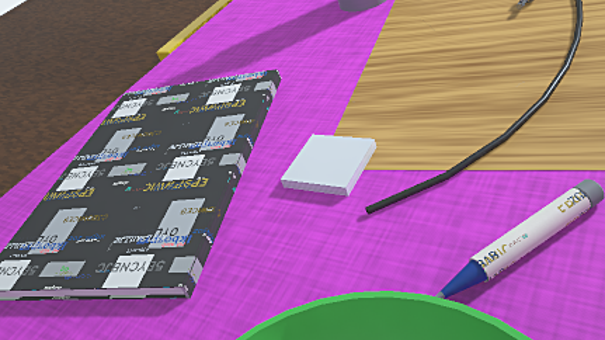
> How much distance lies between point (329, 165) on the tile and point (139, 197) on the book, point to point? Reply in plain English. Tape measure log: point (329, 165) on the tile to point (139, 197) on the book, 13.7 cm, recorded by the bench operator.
13.7 cm, as you mentioned.
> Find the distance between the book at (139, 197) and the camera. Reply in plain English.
Depth: 40.5 cm.
